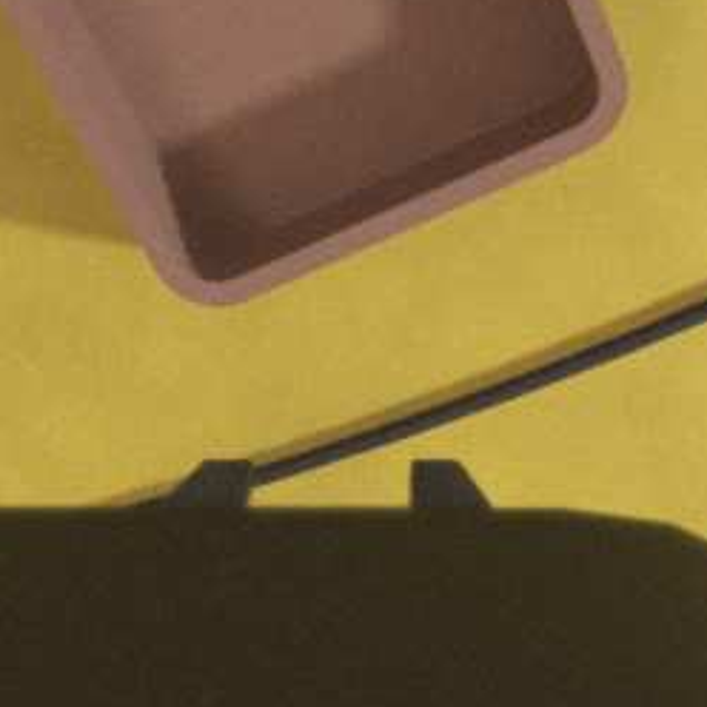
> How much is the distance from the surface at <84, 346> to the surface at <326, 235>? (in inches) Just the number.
3.6
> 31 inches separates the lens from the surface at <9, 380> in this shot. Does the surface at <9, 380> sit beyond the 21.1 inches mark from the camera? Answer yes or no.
Yes
